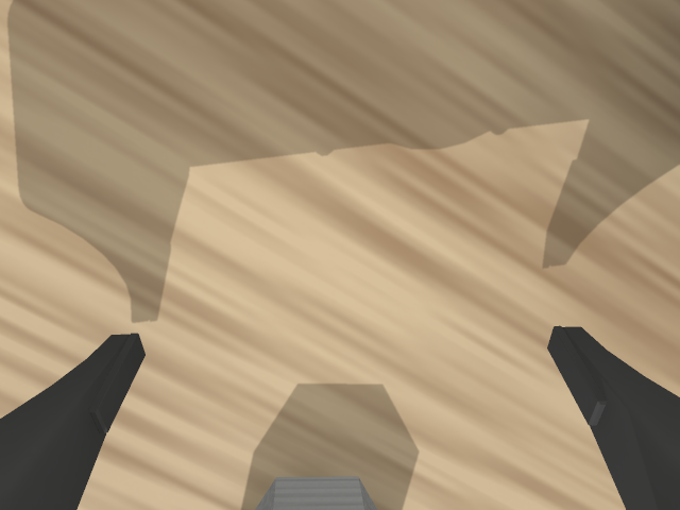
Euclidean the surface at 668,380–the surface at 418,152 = 8 cm
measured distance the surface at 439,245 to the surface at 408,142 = 2.3 cm
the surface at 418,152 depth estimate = 9.5 cm
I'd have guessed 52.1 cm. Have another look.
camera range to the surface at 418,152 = 9.5 cm
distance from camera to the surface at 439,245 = 9.9 cm
